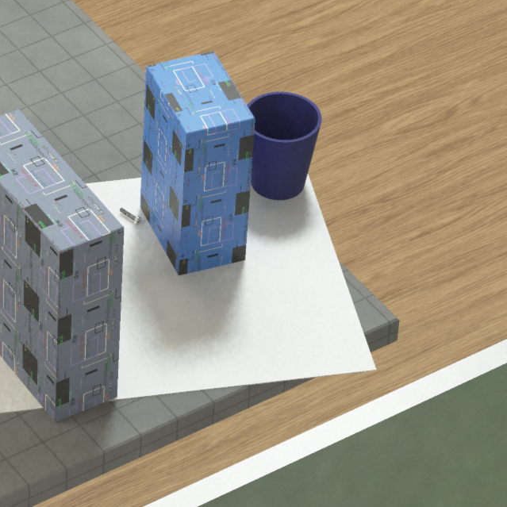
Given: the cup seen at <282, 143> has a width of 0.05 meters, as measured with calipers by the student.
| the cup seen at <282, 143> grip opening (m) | 0.05 |
